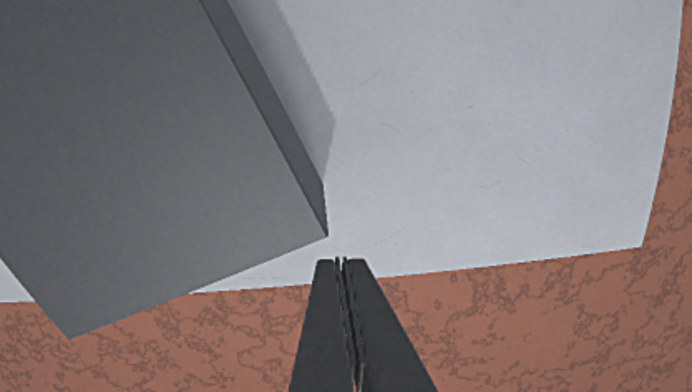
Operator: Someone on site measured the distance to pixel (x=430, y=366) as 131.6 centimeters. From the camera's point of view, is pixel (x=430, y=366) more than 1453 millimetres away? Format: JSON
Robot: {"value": false}
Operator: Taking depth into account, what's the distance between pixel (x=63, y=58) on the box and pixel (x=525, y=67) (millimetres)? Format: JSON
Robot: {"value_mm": 159}
